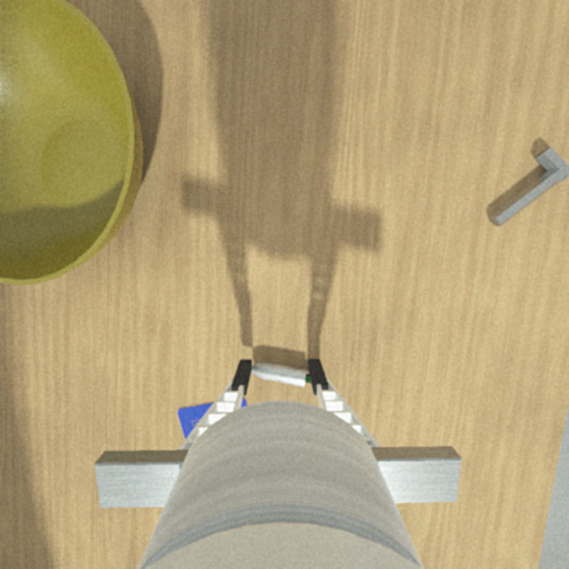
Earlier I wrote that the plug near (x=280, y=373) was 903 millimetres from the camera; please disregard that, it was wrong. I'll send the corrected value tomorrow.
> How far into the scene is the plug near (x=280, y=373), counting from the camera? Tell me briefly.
Roughly 165 millimetres from the viewpoint.
